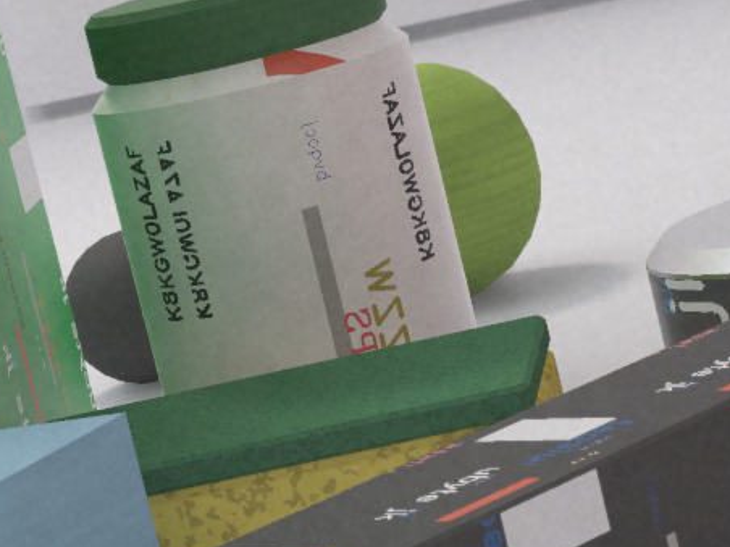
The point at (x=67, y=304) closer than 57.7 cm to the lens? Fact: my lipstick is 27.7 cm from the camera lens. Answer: nope
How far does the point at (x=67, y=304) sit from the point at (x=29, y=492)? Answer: 24.3 cm
